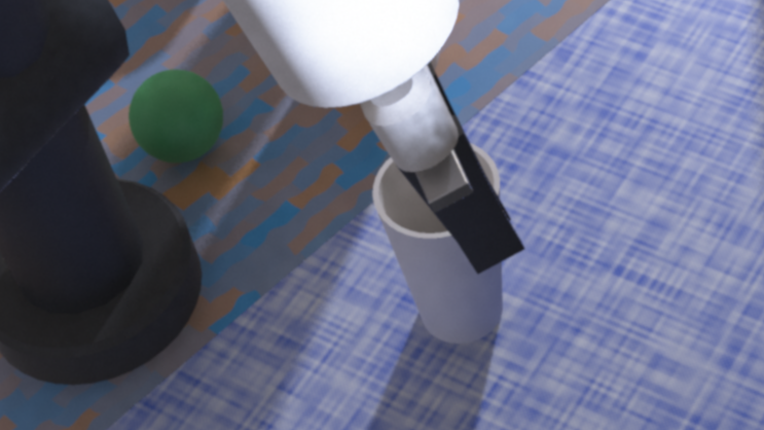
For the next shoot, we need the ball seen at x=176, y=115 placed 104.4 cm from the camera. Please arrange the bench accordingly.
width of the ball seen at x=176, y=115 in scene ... 5.5 cm
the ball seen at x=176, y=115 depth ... 105.7 cm
